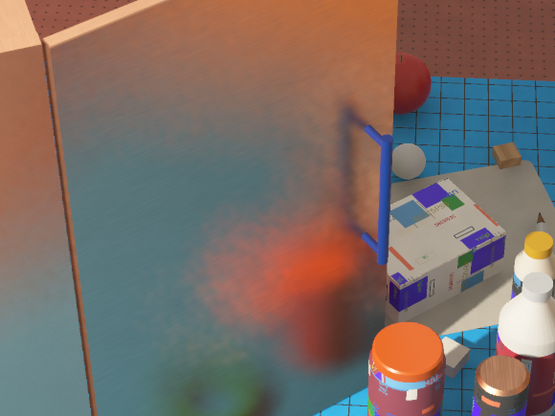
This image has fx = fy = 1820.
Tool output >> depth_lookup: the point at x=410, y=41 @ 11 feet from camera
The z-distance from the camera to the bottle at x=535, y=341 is 6 feet.
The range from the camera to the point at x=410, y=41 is 11 feet.
